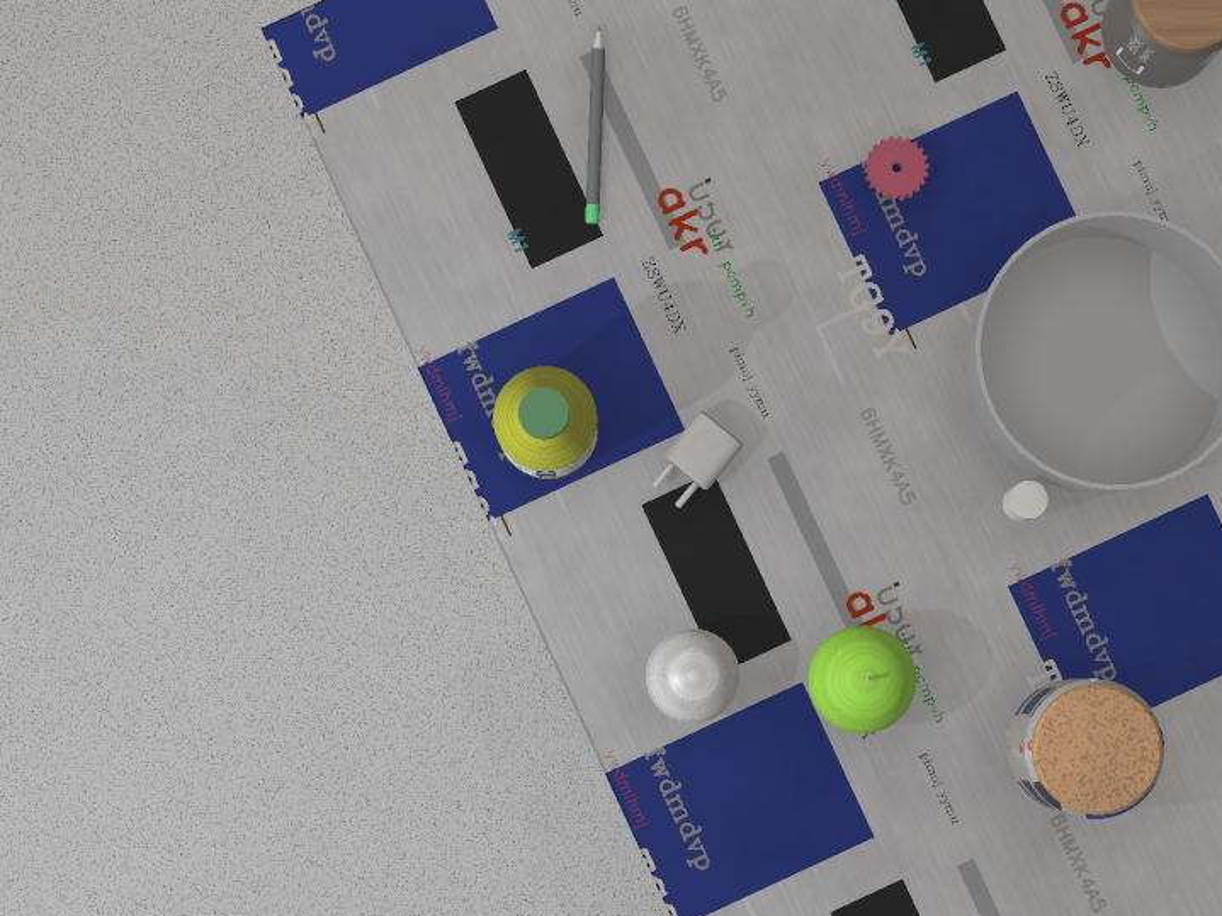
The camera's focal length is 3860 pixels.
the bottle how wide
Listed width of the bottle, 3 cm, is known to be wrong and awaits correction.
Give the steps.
Distance: about 231.8 cm
Edges: (500, 445), (592, 399)
Apparent size = sqrt((592 - 500)^2 + (445 - 399)^2) = 103 px
Real size = distance * apparent size / focal length = 231.8 * 103 / 3860 = 6.2 cm
